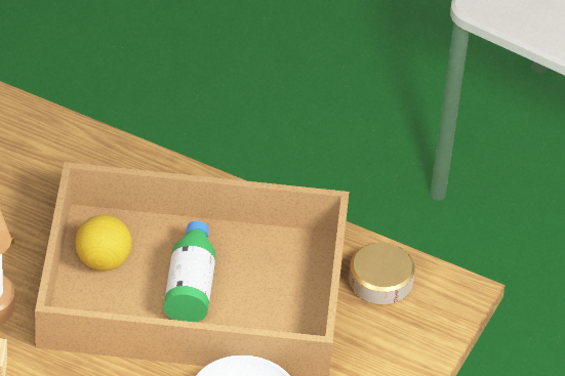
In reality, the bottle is 0.2 ft wide.
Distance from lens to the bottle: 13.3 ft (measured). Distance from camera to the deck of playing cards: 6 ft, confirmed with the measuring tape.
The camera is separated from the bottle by 13.3 ft.
